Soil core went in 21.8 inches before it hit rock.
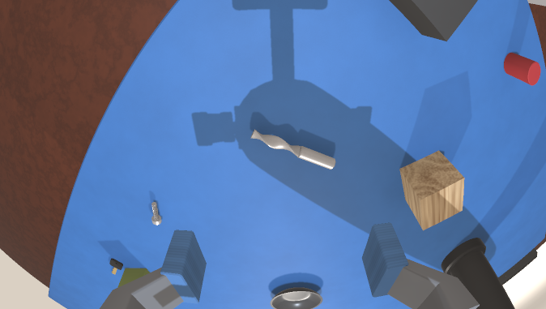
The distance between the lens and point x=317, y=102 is 8 inches.
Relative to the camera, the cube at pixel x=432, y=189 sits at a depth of 7.8 inches.
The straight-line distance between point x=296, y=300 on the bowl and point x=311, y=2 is 16.1 inches.
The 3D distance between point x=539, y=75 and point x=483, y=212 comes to 9 inches.
